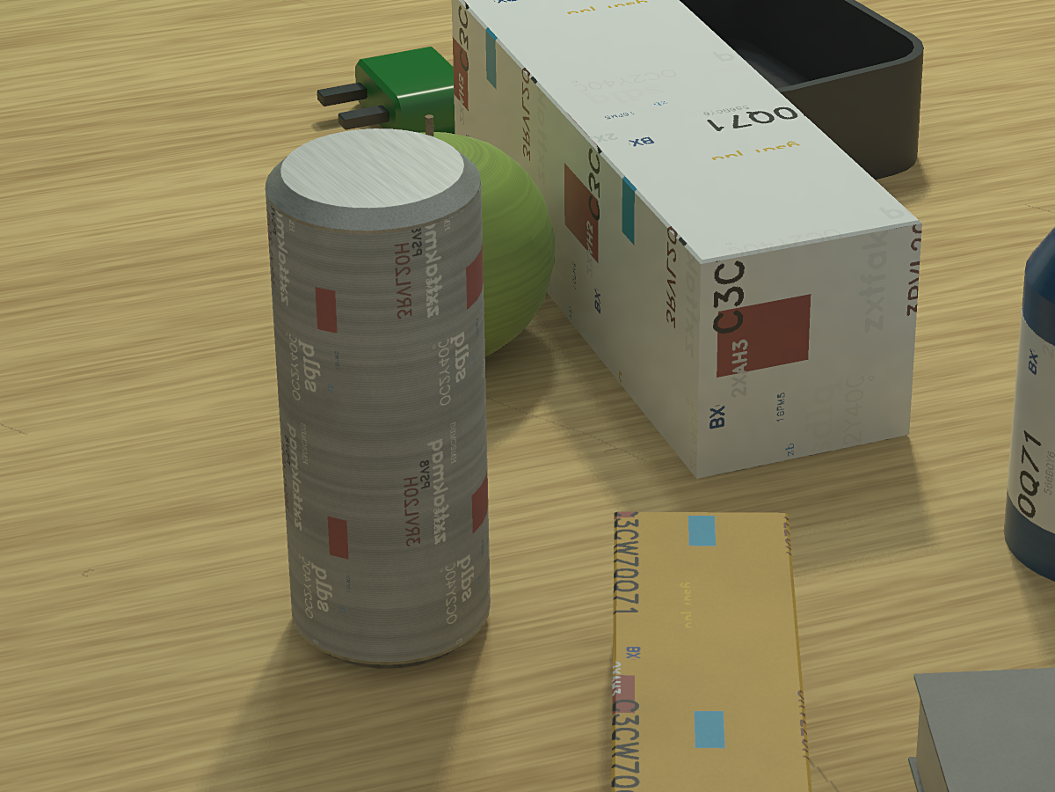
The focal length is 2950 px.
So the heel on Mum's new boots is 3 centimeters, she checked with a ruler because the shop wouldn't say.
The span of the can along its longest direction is 14 centimeters.
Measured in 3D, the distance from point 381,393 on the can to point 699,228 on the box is 14.4 centimeters.
